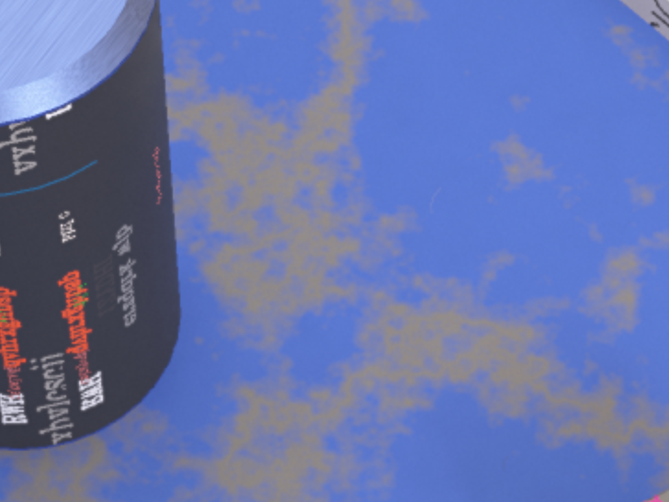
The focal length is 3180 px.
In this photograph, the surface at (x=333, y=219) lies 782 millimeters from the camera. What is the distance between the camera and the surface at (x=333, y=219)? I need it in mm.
782 millimeters.
